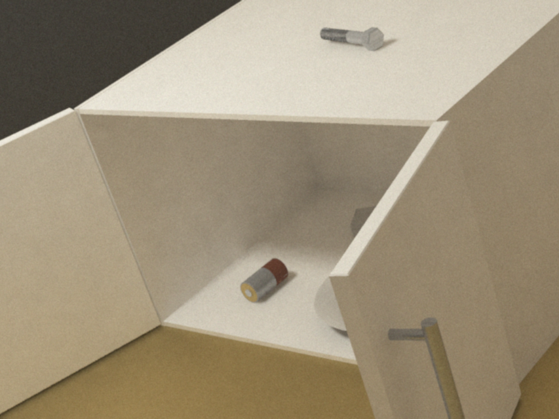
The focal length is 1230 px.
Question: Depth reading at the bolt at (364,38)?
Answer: 111.8 cm

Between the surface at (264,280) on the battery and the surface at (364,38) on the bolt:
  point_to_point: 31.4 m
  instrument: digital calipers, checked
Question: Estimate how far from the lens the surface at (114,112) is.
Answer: 119.5 cm

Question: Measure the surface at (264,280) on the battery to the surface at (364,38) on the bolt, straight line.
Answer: 31.4 m can't be right. It looks like about 31.4 cm.

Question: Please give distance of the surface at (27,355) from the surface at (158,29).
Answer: 70.6 cm

